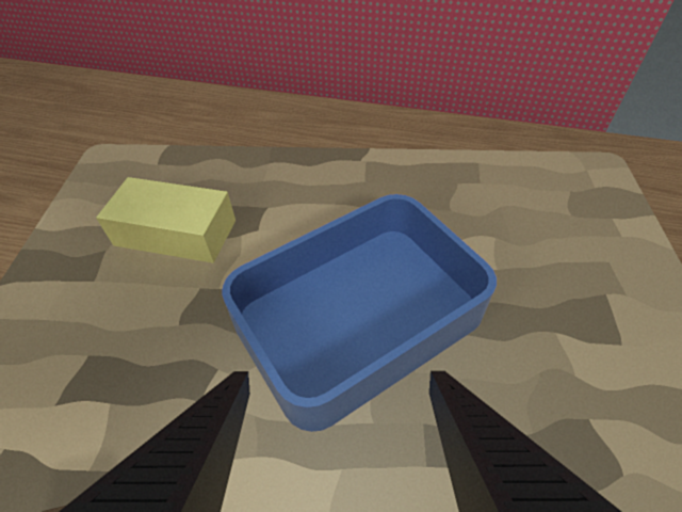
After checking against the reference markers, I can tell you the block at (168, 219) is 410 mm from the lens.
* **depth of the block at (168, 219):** 410 mm
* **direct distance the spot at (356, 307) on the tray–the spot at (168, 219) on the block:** 189 mm
